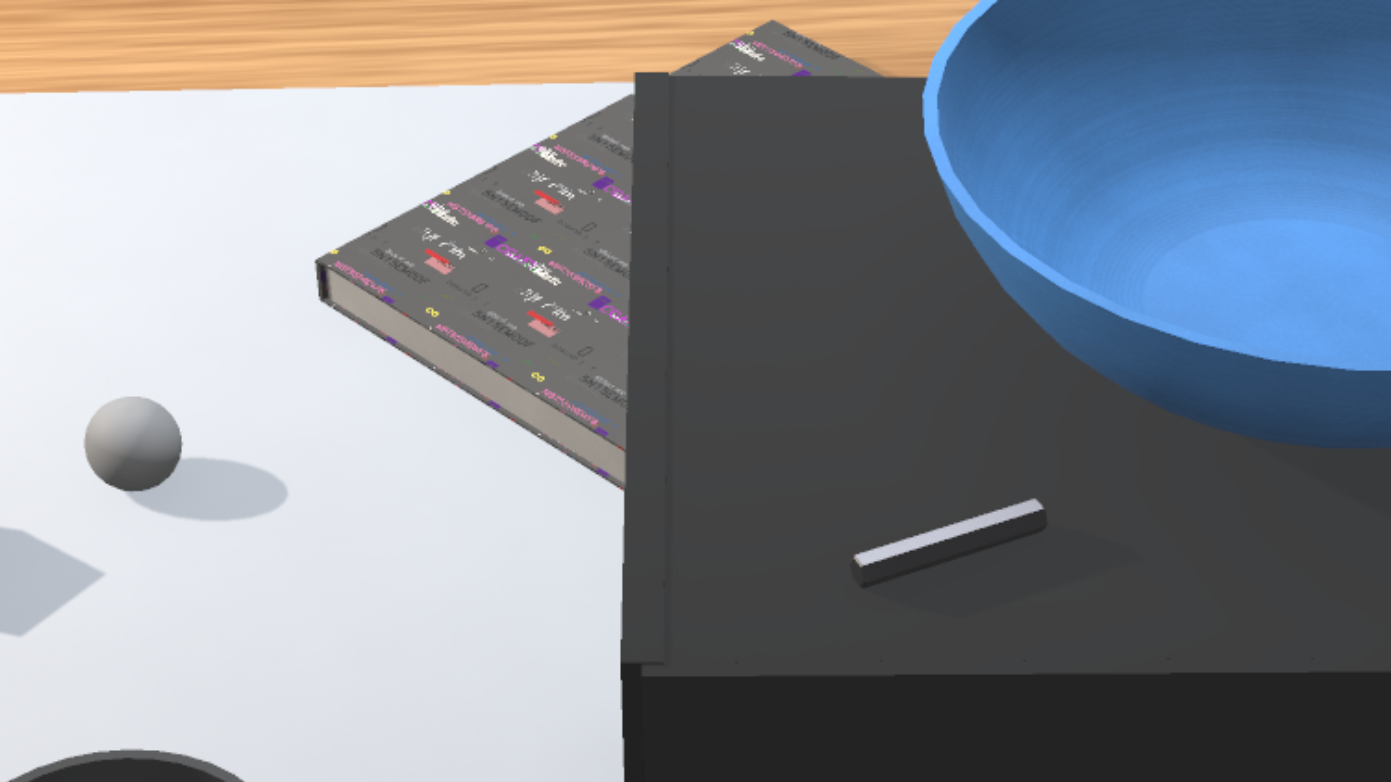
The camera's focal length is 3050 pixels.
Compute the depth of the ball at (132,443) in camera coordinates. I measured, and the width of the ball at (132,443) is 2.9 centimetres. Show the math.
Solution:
Actual size ≈ 2.9 cm (given)
Opposite edges: (84, 443), (180, 443)
Size in pixels = 180 − 84 = 96 px
Depth = focal length × actual size / size in pixels = 3050 × 2.9 / 96 = 92.1 cm
